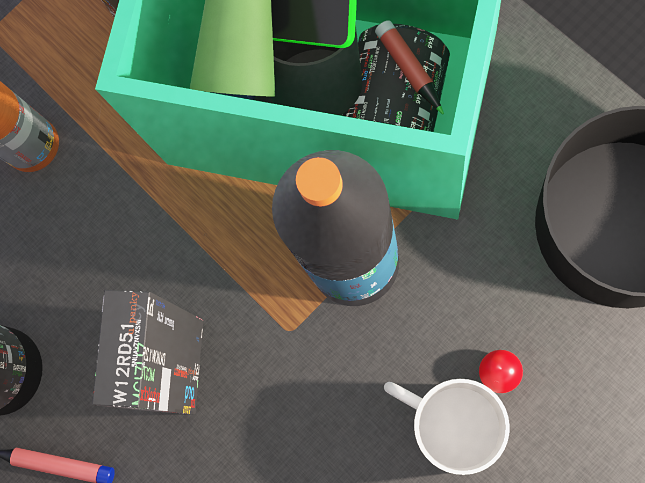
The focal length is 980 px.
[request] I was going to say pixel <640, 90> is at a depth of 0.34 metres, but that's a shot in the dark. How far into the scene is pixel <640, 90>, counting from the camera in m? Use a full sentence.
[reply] Pixel <640, 90> has a depth from the camera of 1.93 metres.
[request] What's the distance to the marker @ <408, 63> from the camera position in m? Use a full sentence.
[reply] Relative to the camera, the marker @ <408, 63> sits at a depth of 0.88 metres.
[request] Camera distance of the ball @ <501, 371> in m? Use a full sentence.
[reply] The camera is separated from the ball @ <501, 371> by 0.89 metres.
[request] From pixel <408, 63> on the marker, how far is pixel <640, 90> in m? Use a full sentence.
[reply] The Euclidean distance from pixel <408, 63> on the marker to pixel <640, 90> measures 1.2 metres.
